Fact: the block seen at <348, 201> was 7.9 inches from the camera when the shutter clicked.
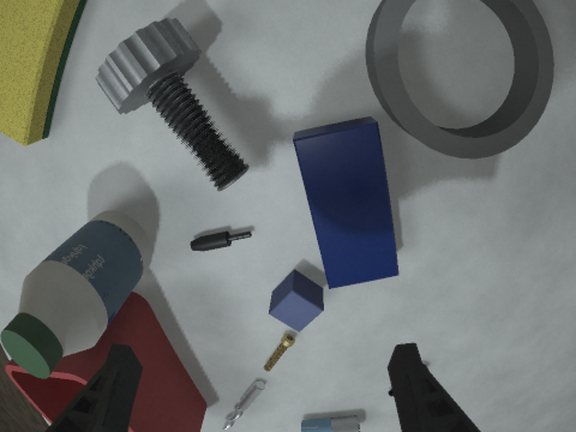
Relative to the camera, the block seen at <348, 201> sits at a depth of 7.9 inches.
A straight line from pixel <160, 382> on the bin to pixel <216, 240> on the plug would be 5.8 inches long.
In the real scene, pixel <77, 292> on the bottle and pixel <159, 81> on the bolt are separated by 5 inches, point to point.
